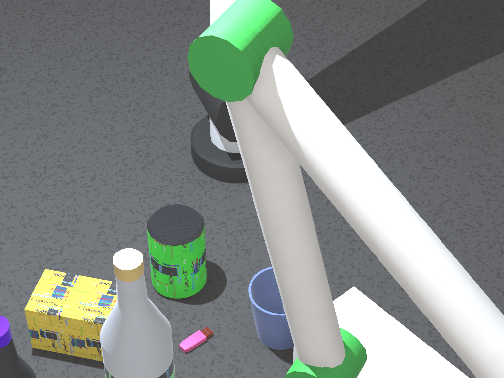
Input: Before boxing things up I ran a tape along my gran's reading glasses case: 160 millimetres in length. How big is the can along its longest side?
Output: 125 millimetres.
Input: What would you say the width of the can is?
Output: 72 millimetres.
